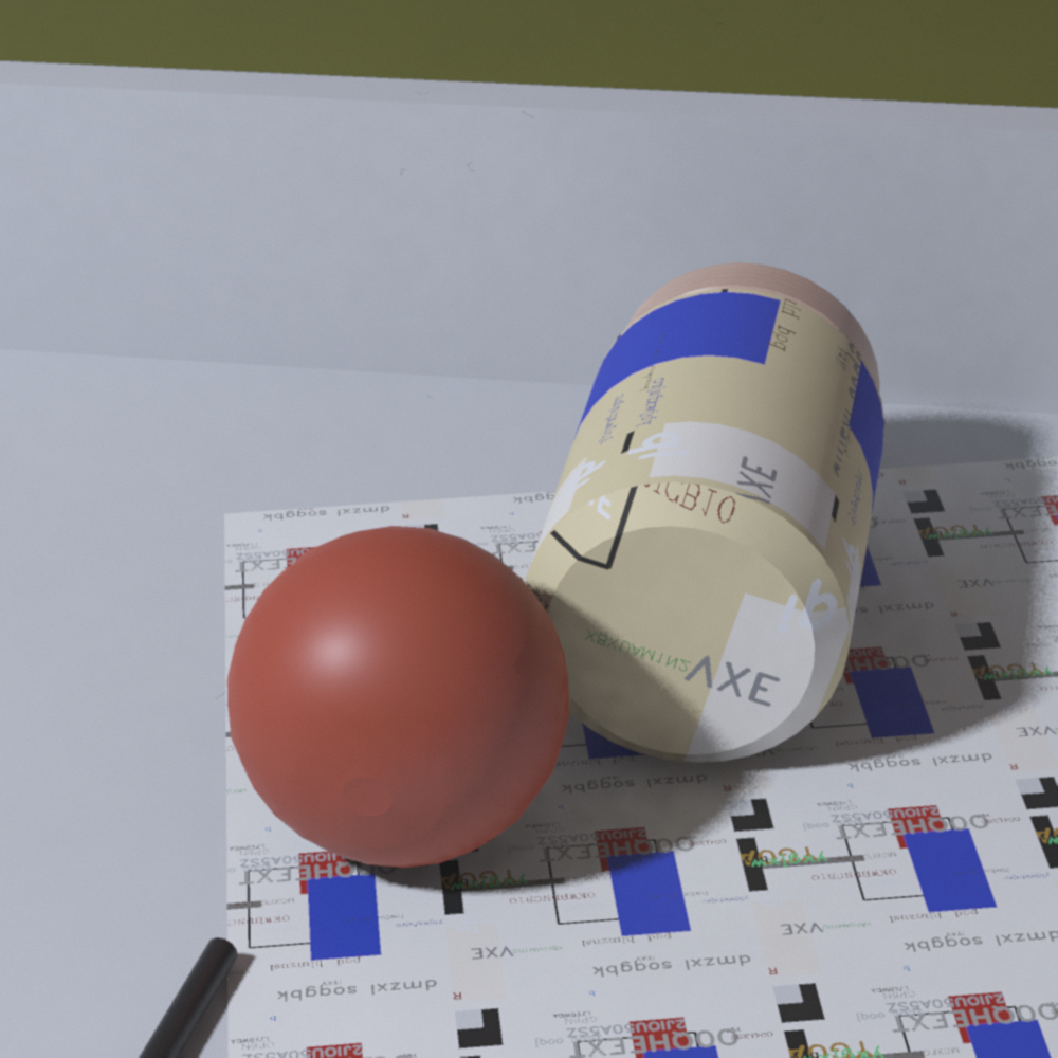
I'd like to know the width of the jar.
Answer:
I'd put it at 0.06 m.
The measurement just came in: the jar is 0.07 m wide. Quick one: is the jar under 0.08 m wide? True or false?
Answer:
true
